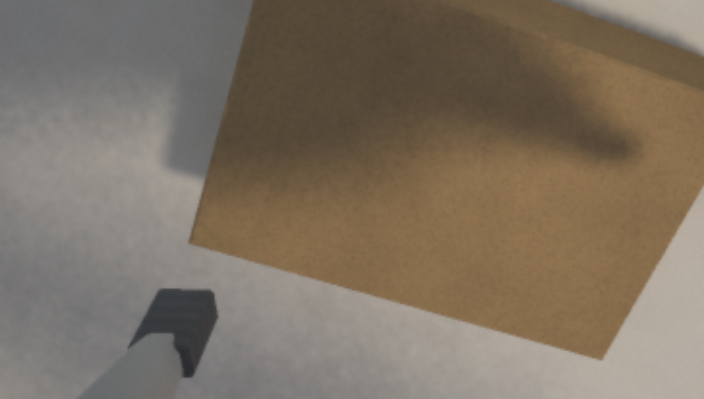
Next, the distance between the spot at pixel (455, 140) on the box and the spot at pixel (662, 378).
11.8cm

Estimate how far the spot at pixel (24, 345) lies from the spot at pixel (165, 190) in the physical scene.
7.2cm

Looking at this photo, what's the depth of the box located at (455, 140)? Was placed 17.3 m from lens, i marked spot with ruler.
Roughly 17.3cm. The 17.3 m figure must have the wrong number or unit.

